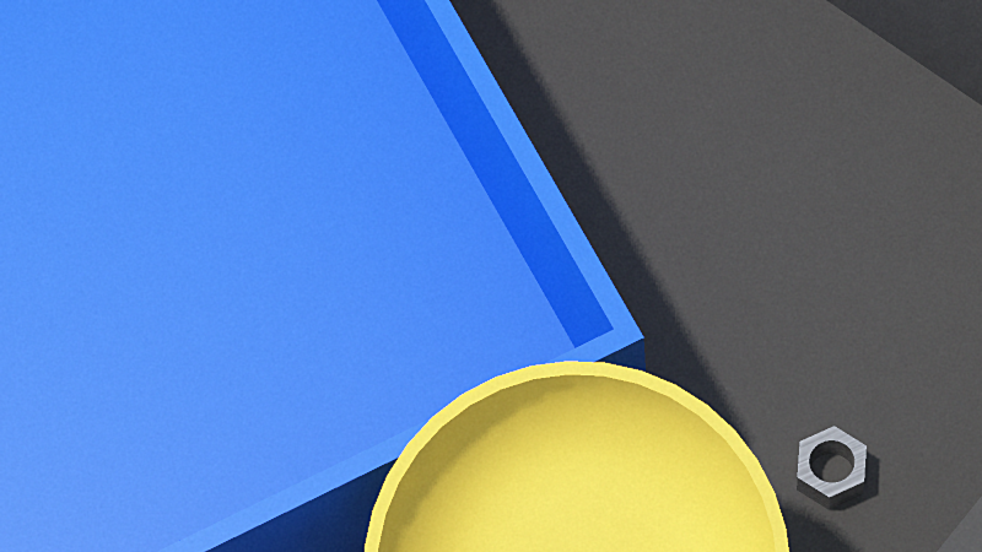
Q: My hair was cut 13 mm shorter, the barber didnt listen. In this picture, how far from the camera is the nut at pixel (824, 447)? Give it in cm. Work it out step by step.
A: Actual span: about 1.6 cm
Edge pixels: (797, 465), (865, 470)
Span in the image = sqrt((865 - 797)^2 + (470 - 465)^2) = 68 px
Focal length: about 4040 px
Depth = focal length * actual span / span in the image = 4040 * 1.6 / 68 = 95.1 cm
